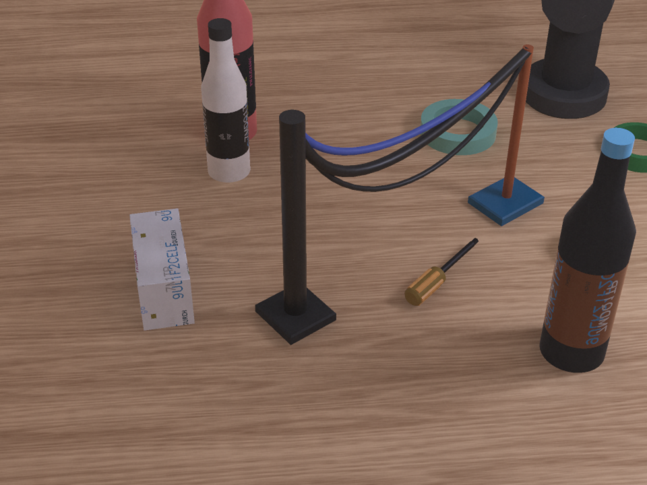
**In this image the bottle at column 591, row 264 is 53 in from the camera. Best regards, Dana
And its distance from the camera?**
The camera is 53 in from the bottle at column 591, row 264.

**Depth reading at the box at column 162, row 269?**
That's 59 in.

